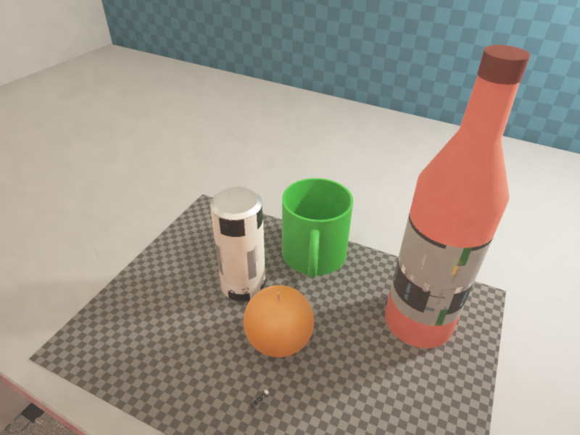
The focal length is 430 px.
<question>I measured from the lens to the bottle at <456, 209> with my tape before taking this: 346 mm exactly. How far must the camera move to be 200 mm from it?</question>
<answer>146 mm.</answer>
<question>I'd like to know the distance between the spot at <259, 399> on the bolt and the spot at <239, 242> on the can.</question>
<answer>152 mm.</answer>
